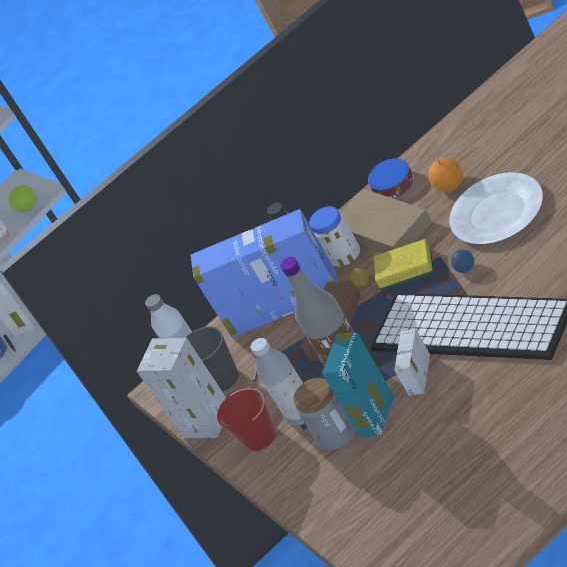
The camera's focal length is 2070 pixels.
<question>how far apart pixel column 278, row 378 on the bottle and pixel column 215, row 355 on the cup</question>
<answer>0.2m</answer>
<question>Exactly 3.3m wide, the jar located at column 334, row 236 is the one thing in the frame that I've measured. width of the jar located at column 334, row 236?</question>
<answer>3.3m can't be right. It looks like about 0.06m.</answer>
